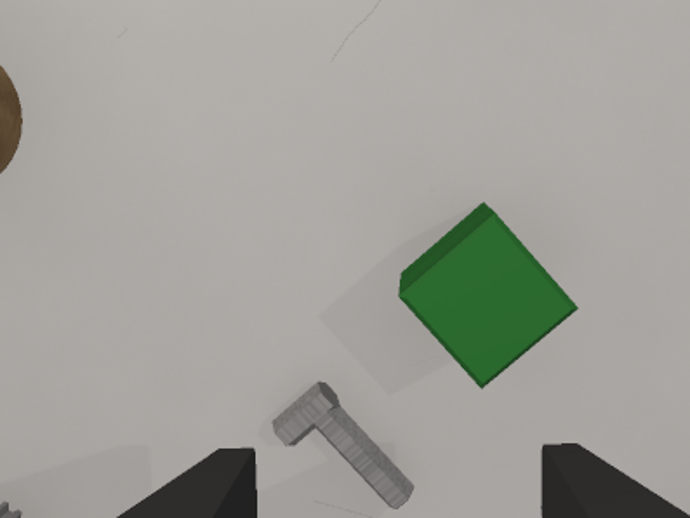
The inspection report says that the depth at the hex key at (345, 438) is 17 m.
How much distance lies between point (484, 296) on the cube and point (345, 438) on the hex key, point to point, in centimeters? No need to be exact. Somewhere around 6 centimeters.
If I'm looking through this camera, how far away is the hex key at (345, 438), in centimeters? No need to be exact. About 17 centimeters, going by the photo. Is 17 m a typo?
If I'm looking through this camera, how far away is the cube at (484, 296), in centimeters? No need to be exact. Approximately 14 centimeters.
